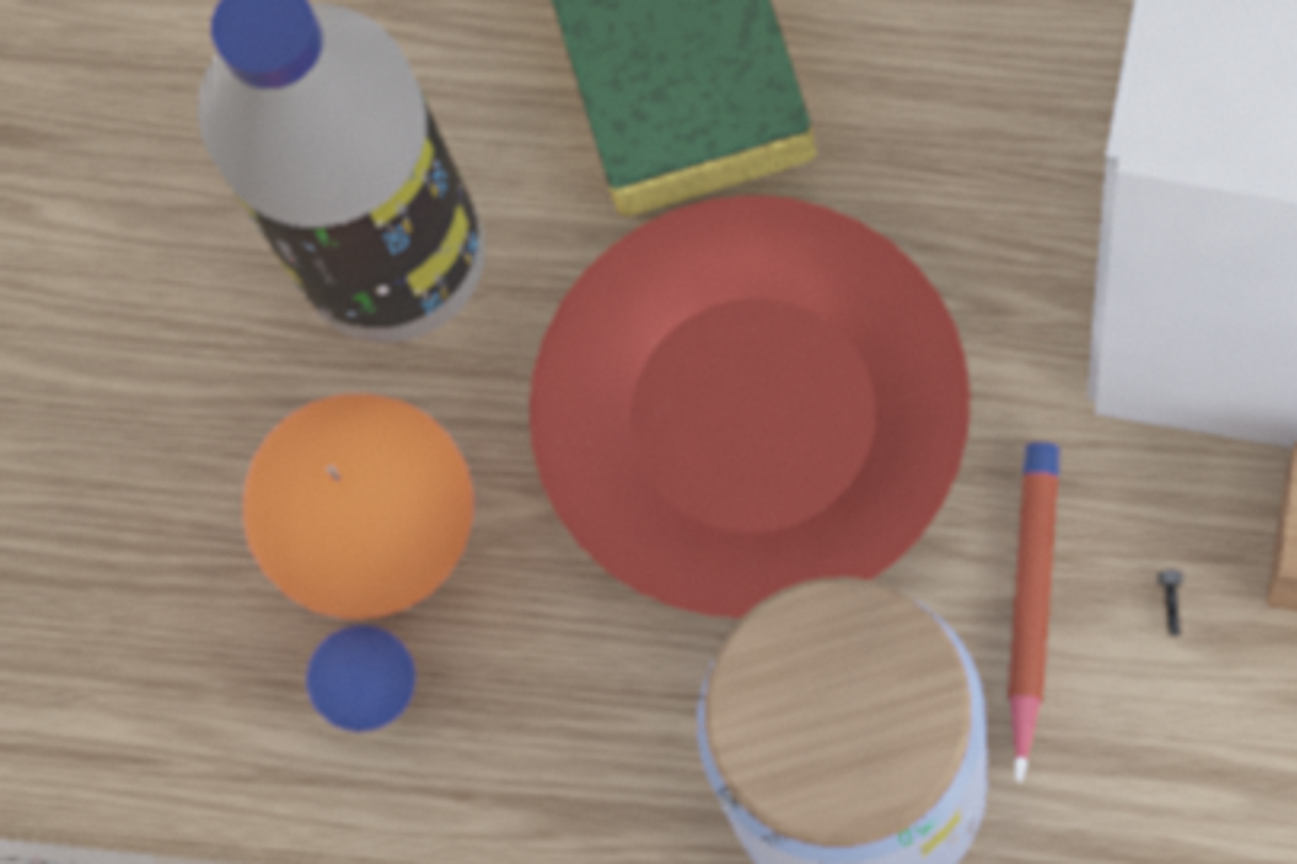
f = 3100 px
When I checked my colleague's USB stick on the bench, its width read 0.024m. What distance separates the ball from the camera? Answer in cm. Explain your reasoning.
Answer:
Actual size ≈ 3.3 cm
Edge pixels: (324, 716), (398, 642)
Size in the image = √((398 − 324)² + (716 − 642)²) = 105 px
Distance from the camera = focal length × actual size / size in the image = 3100 × 3.3 / 105 = 97.4 cm
